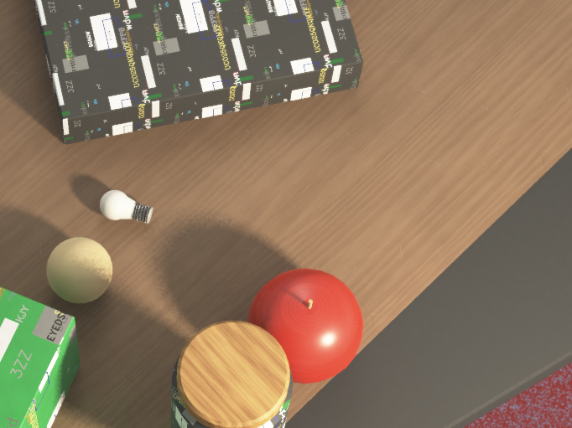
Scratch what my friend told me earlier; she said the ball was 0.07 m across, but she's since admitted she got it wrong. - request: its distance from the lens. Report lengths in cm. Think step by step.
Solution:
Physical size ≈ 4.1 cm
Edge pixels: (47, 270), (111, 270)
Size in pixels = 111 - 47 = 64 px
Focal length ≈ 1790 px
Distance = focal length · physical size / size in pixels = 1790 · 4.1 / 64 = 114.7 cm
